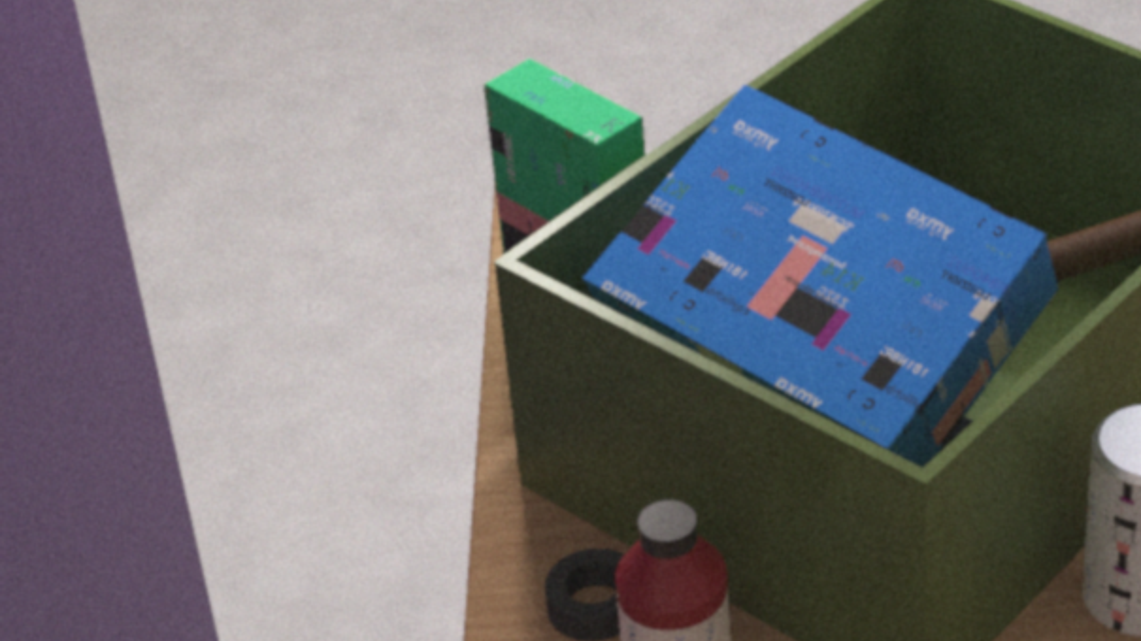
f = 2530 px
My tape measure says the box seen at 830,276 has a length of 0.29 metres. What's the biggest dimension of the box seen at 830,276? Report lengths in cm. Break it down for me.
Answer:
True size = 29.0 cm (your figure)
There's nothing to calculate: the length is 29.0 cm.
